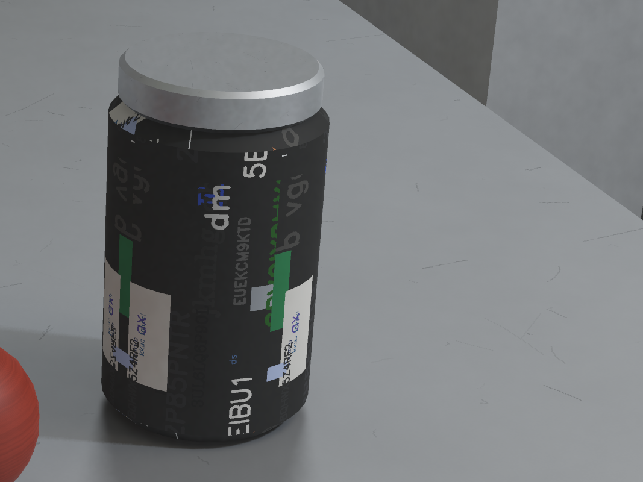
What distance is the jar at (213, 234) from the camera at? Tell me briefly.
Depth: 59.9cm.
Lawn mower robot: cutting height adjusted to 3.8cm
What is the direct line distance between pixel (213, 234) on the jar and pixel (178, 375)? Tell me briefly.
approx 5.7cm
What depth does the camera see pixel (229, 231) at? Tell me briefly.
Roughly 59.9cm from the viewpoint.
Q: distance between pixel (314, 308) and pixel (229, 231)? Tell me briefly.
I get 6.4cm.
